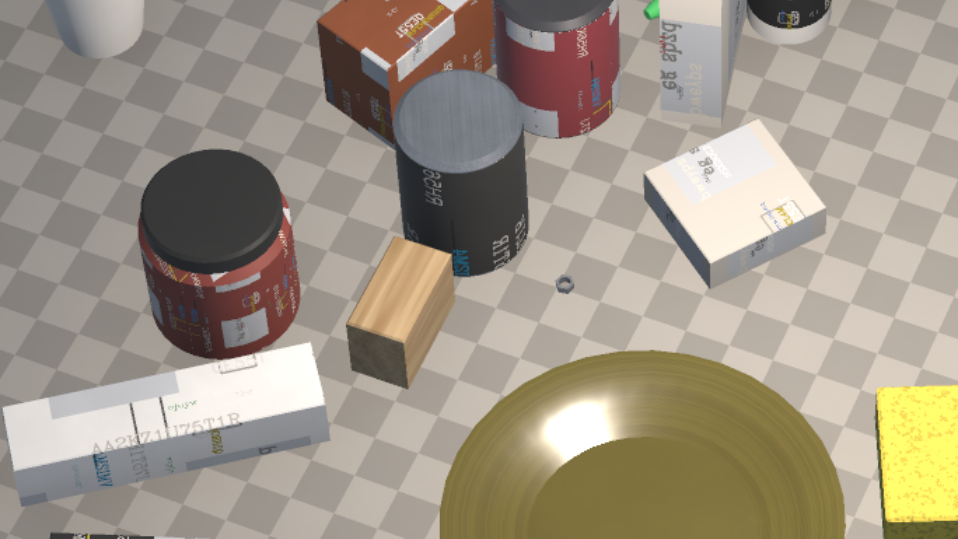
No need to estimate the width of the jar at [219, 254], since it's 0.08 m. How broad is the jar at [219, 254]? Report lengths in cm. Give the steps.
True span ≈ 8.0 cm (given)
Answer: 8.0 cm
